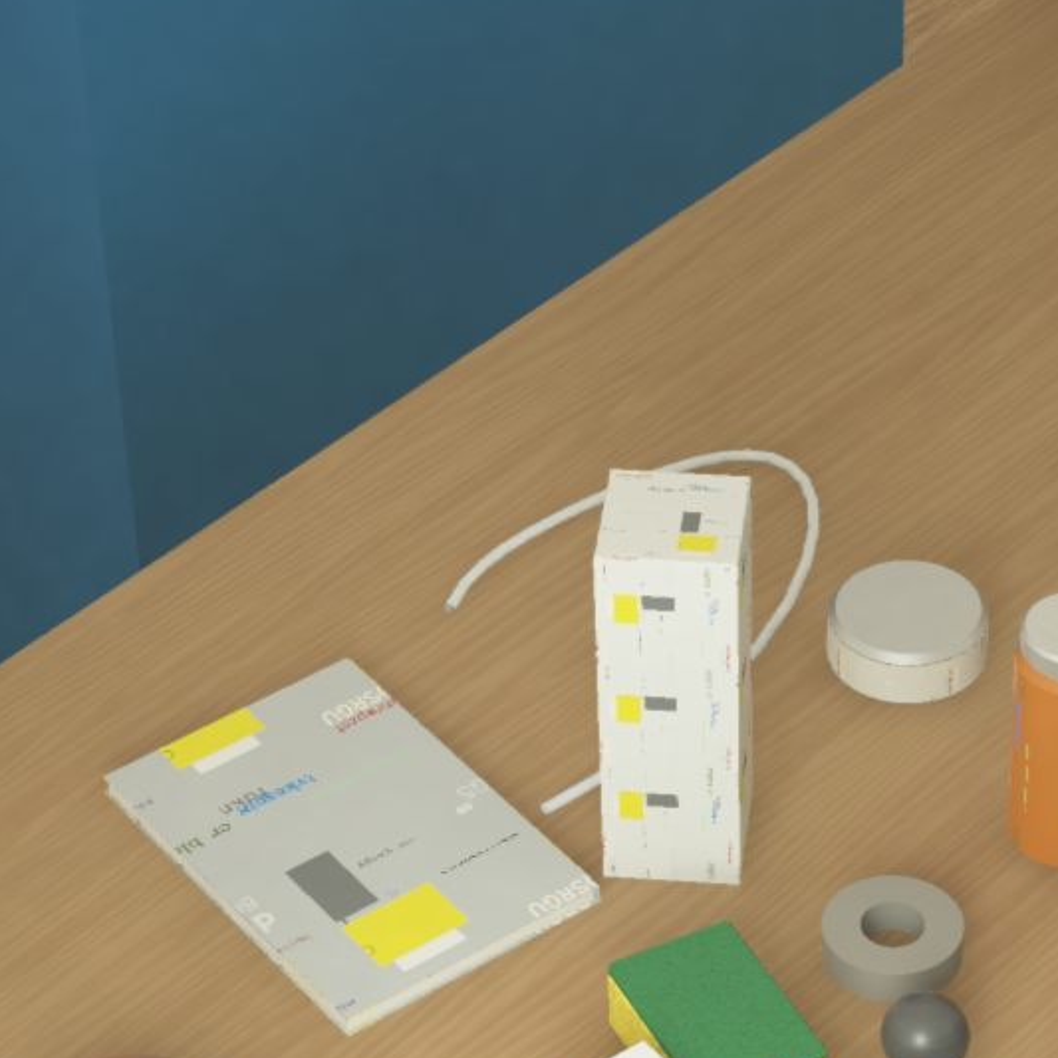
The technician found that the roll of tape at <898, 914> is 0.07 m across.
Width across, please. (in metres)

0.07 m

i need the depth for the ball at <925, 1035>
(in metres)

~2.2 m

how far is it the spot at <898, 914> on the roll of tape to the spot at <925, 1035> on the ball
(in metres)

~0.12 m

